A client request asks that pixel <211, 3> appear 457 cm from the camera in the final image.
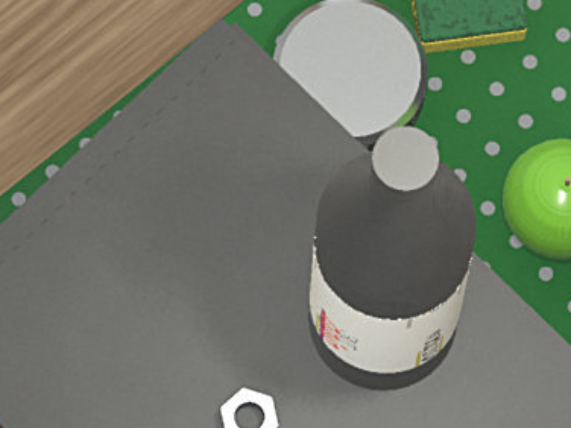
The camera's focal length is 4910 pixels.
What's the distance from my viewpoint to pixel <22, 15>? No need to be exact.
345 cm
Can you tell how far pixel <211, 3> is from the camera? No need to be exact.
345 cm
